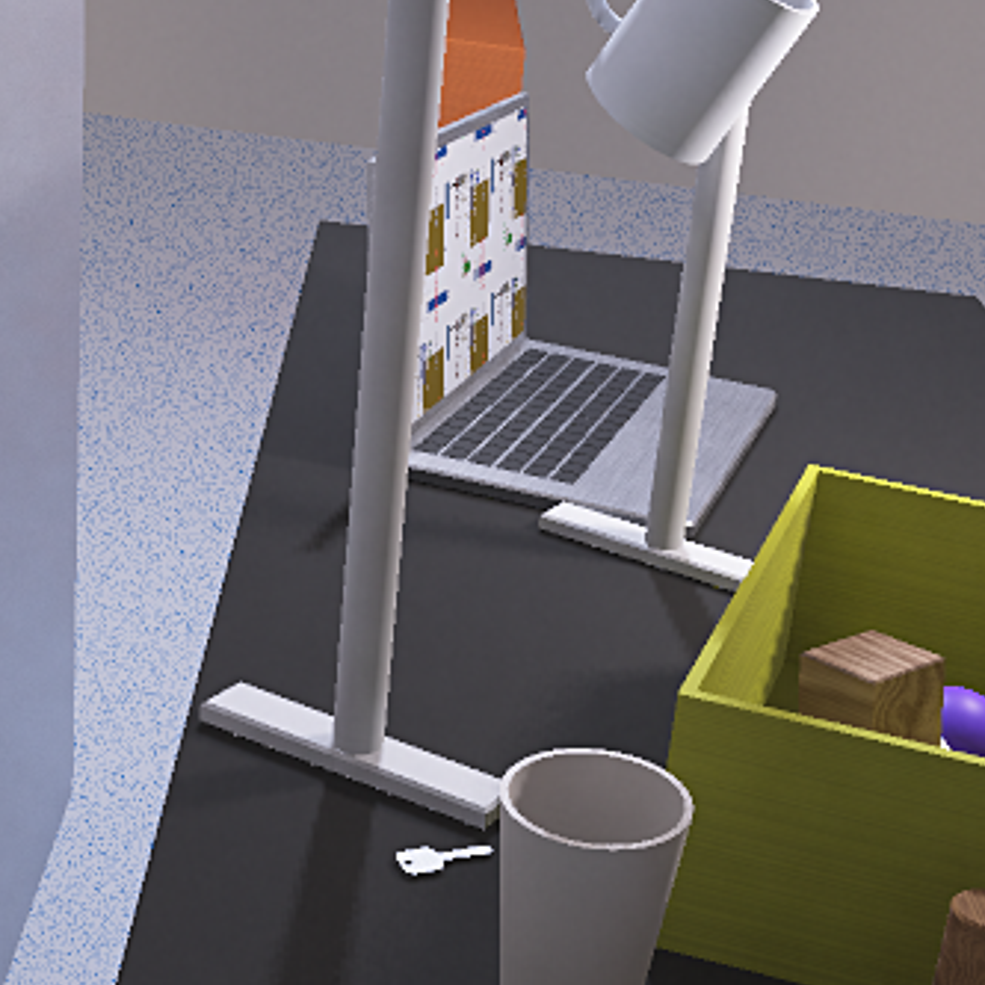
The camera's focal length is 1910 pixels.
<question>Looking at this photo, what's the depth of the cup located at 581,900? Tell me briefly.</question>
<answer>The camera is separated from the cup located at 581,900 by 68.5 centimetres.</answer>
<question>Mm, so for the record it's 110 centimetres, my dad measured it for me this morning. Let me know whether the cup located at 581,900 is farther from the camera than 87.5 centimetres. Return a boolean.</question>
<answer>True</answer>
